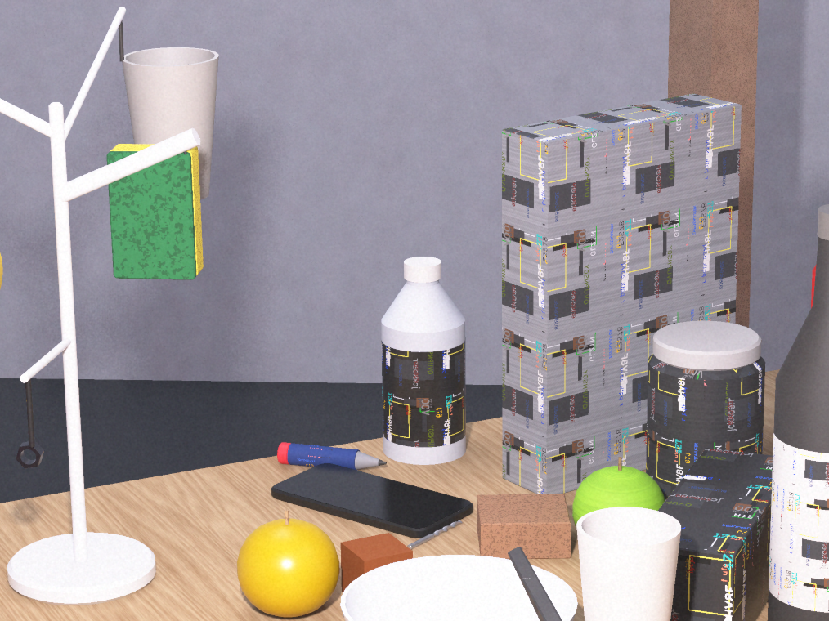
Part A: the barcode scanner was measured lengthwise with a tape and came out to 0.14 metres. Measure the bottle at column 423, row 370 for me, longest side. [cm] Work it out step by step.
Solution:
Distance from the camera ~ 199.0 cm
Edges: (422, 256), (425, 464)
Apparent span = sqrt((425 - 422)**2 + (464 - 256)**2) = 208 px
Focal length ~ 2480 px
True span = distance from the camera * apparent span / focal length = 199.0 * 208 / 2480 = 16.7 cm
